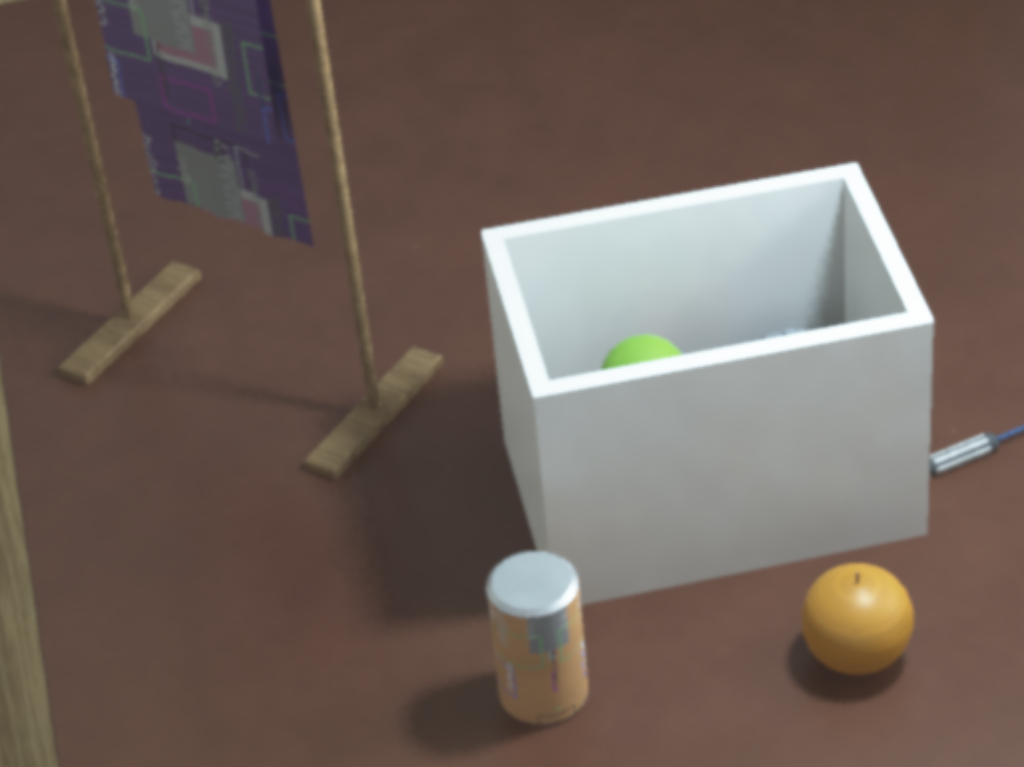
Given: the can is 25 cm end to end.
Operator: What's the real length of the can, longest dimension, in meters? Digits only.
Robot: 0.25
